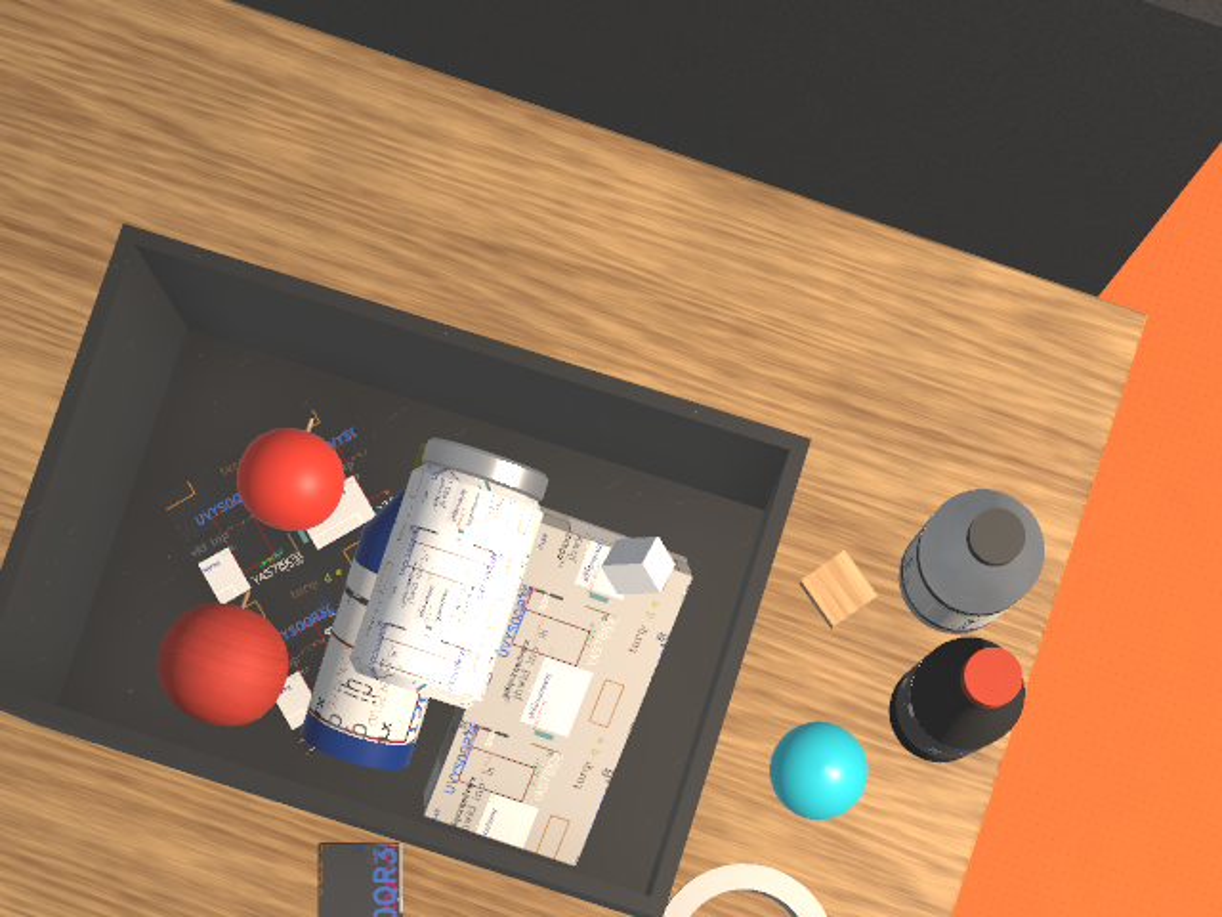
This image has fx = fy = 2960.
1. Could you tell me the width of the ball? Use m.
Approx. 0.06 m.
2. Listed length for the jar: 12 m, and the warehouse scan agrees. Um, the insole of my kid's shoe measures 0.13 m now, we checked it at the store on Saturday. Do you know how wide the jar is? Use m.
Approx. 0.07 m.
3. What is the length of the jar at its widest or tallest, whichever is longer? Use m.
I think there's been a mix-up: it looks like 0.13 m, not 12 m.
